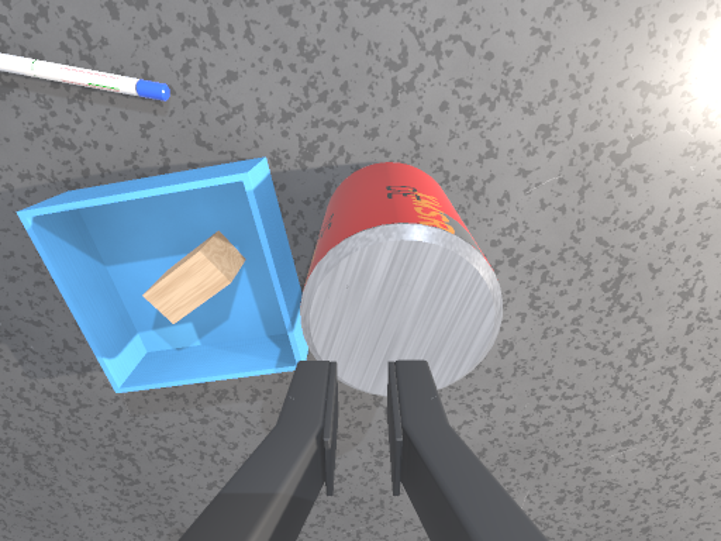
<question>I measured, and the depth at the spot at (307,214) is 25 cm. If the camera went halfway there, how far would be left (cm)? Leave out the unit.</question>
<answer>12.5</answer>
